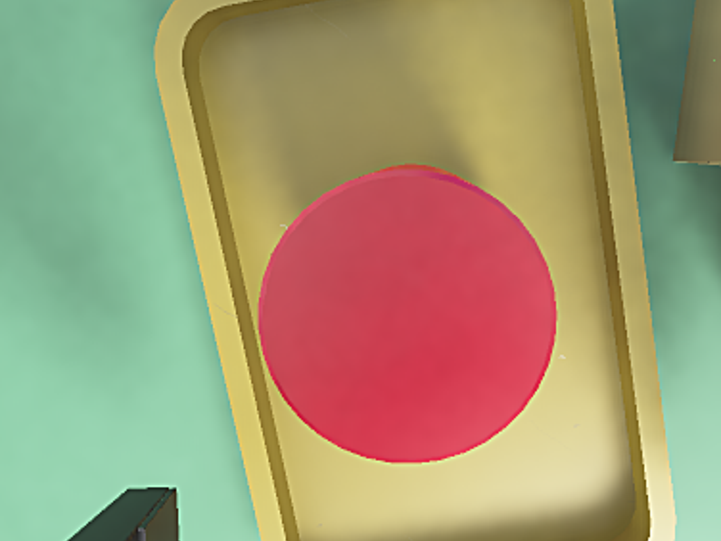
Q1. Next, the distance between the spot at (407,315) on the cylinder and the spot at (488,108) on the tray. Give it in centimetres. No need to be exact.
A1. ~8 centimetres.

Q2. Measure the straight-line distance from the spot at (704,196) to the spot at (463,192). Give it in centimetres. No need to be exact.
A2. ~9 centimetres.

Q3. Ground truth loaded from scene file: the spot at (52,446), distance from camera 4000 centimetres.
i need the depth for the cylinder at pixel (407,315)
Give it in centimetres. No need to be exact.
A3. ~11 centimetres.

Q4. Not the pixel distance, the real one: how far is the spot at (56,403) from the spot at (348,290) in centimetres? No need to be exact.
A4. ~11 centimetres.

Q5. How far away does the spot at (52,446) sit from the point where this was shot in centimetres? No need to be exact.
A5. I think there's been a mix-up: it looks like 19 centimetres, not 4000 centimetres.

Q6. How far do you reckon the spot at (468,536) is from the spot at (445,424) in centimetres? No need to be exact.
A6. ~9 centimetres.

